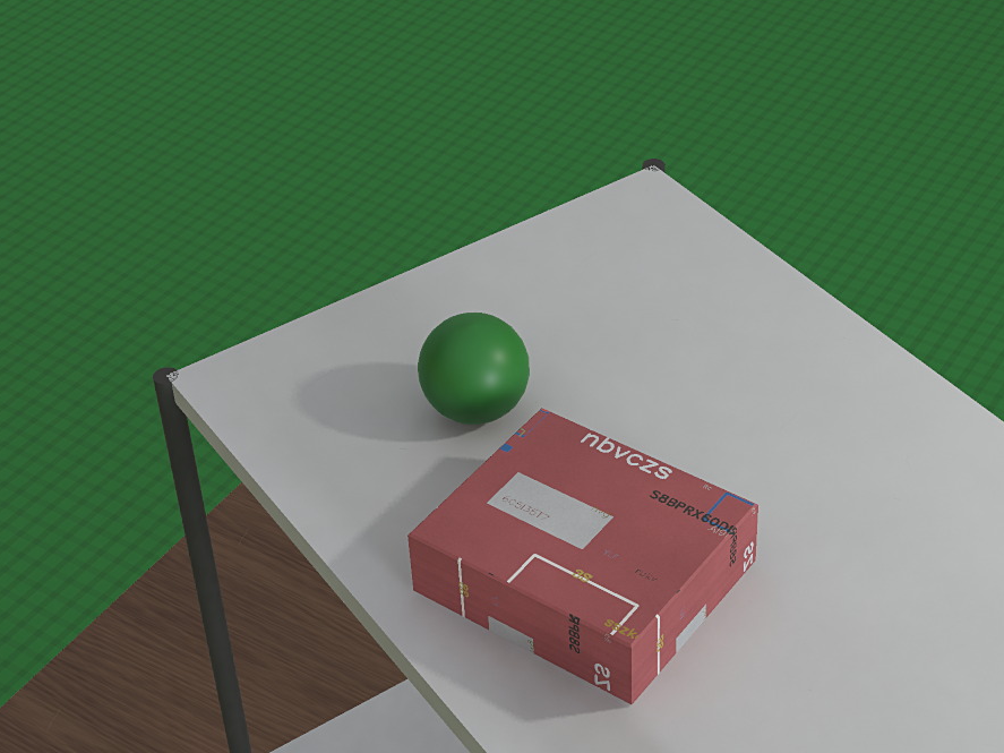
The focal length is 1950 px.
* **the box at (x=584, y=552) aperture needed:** 3.5 in
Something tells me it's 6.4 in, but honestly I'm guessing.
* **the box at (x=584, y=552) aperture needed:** 3.5 in
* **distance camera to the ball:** 26.5 in
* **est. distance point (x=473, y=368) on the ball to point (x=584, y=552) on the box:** 3.6 in
